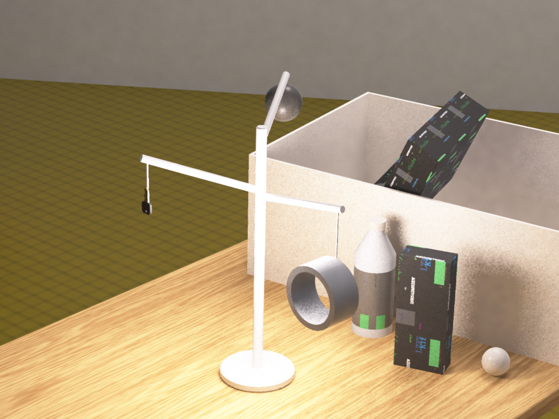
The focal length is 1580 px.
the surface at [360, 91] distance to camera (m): 5.45
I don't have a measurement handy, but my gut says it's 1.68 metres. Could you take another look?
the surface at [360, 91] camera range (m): 5.45
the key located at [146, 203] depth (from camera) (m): 2.23
